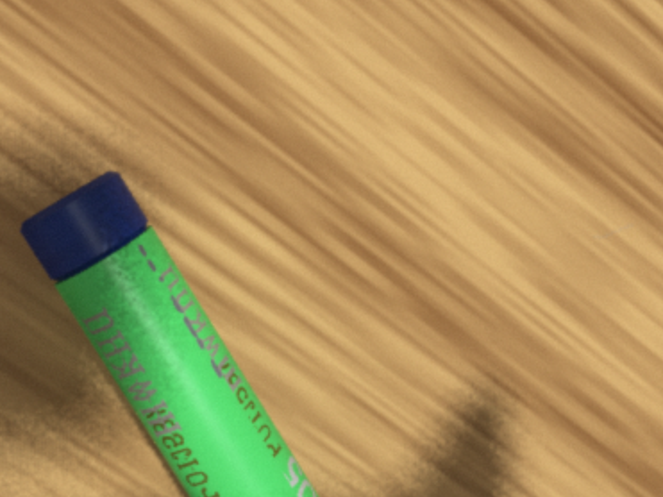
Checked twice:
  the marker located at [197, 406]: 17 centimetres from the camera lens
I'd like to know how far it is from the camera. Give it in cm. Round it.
17 centimetres.
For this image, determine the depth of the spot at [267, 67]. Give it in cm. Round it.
19 centimetres.
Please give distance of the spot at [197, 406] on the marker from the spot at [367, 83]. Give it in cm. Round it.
7 centimetres.
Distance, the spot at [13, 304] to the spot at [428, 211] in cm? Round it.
7 centimetres.
